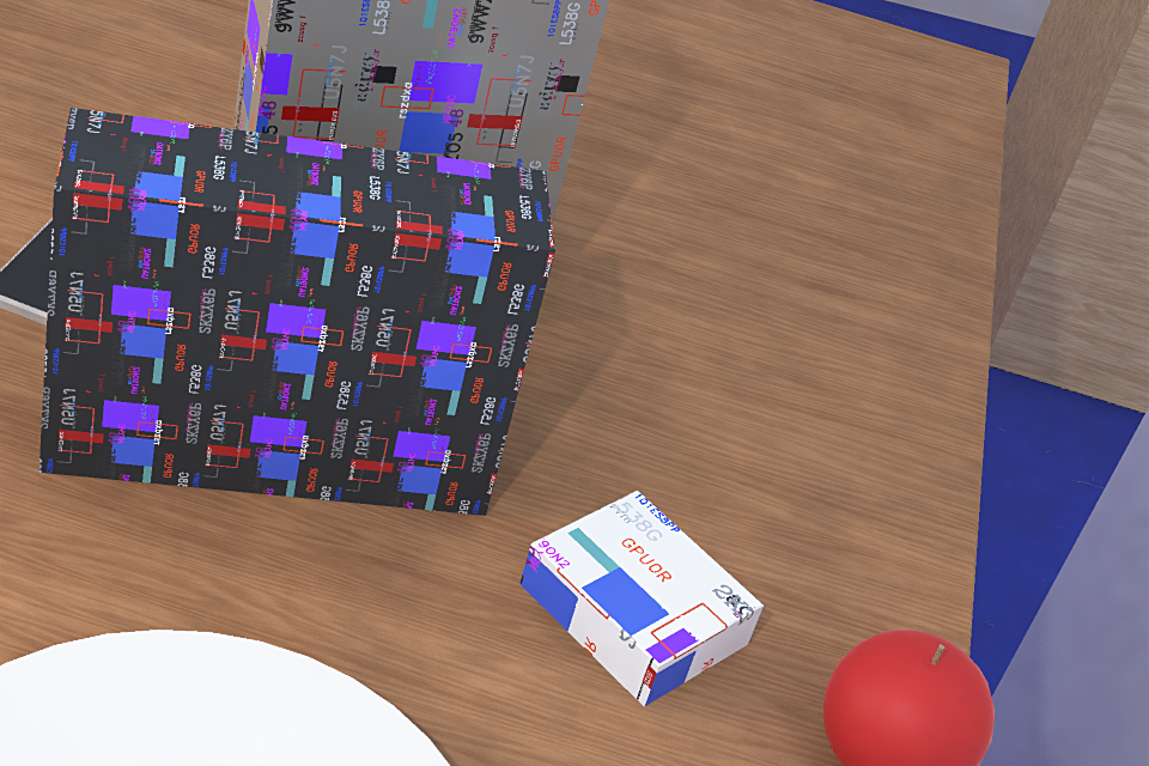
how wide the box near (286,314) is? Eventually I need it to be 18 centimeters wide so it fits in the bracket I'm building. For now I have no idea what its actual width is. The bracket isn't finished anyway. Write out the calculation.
Depth ≈ 83.7 cm
Edge pixels: (49, 289), (528, 352)
Span in pixels = √((528 - 49)² + (352 - 289)²) = 483 px
Focal length ≈ 1950 px
True span = depth × span in pixels / focal length = 83.7 × 483 / 1950 = 20.7 cm
